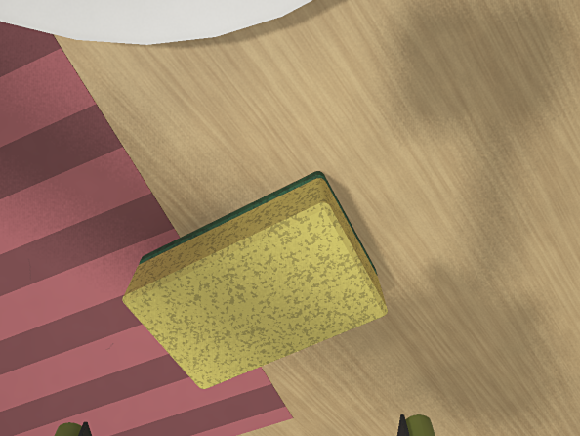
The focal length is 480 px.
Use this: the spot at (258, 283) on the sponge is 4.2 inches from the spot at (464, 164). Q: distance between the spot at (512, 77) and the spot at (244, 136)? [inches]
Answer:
Taking depth into account, the spot at (512, 77) and the spot at (244, 136) are 4.5 inches apart.
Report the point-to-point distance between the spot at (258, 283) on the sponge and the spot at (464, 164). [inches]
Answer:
Measured in 3D, the distance from the spot at (258, 283) on the sponge to the spot at (464, 164) is 4.2 inches.
